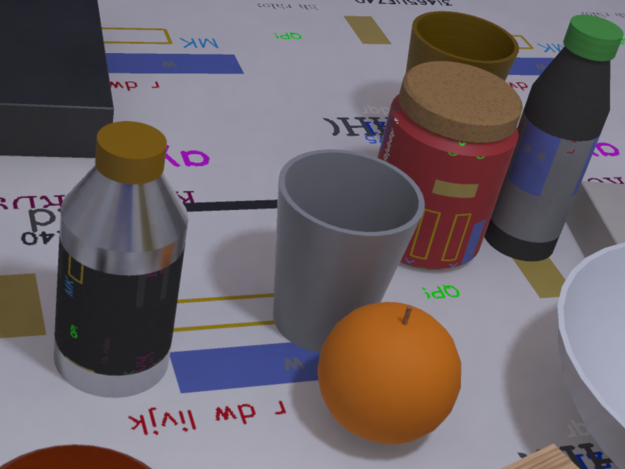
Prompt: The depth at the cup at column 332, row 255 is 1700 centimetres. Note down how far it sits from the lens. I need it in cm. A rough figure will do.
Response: About 52 centimetres, going by the photo. Is 1700 centimetres a typo?

